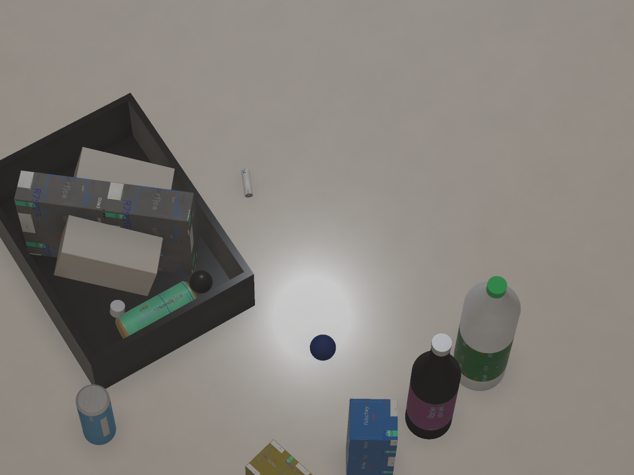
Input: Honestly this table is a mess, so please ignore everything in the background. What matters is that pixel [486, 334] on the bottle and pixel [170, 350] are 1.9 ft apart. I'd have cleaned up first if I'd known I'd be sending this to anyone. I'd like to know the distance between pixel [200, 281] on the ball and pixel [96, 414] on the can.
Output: Straight line: 1 ft.
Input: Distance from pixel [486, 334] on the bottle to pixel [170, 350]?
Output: It comes to 1.9 ft.
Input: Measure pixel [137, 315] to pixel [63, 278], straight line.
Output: Straight line: 0.6 ft.
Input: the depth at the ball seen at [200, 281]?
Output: 11 ft.
